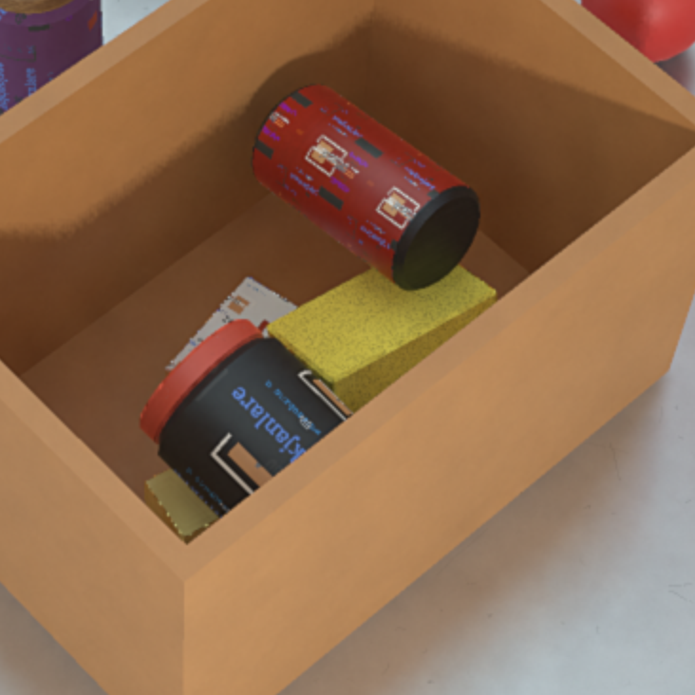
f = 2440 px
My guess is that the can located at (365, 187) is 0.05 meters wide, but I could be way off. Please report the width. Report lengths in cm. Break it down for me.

Depth ≈ 132.4 cm
Edge pixels: (331, 234), (399, 138)
Apparent size = √((399 − 331)² + (234 − 138)²) = 118 px
Physical size = depth × apparent size ÷ focal length = 132.4 × 118 ÷ 2440 = 6.4 cm
